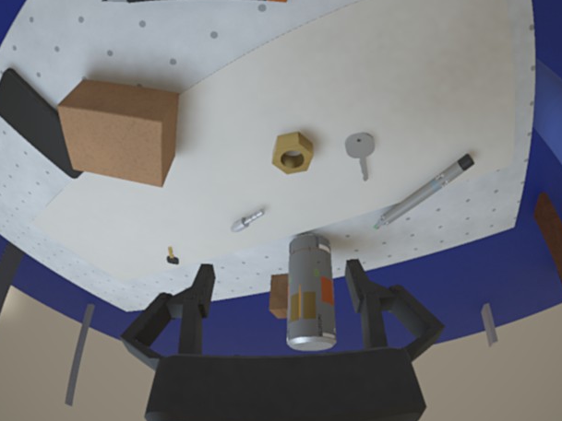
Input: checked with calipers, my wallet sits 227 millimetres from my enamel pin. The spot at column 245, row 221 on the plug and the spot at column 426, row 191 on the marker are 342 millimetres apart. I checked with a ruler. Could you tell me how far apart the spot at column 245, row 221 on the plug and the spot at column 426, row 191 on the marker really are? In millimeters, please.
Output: 342 millimetres
